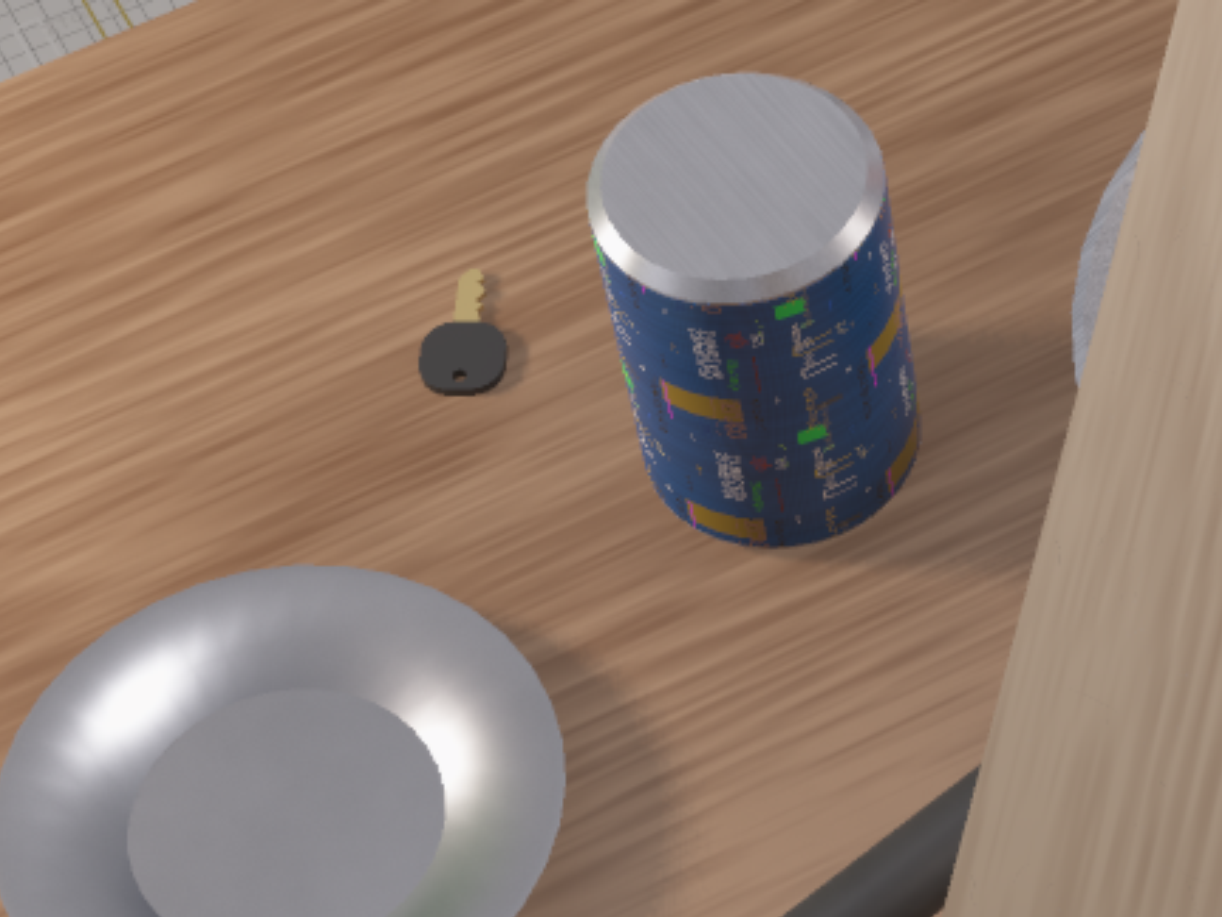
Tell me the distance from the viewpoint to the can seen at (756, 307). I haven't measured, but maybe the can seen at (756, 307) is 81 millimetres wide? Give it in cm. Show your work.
Physical size ~ 7.2 cm
Endpoints: (618, 338), (901, 282)
Apparent size = sqrt((901 - 618)**2 + (338 - 282)**2) = 288 px
Focal length ~ 4810 px
Distance from the camera = focal length * physical size / apparent size = 4810 * 7.2 / 288 = 120.2 cm
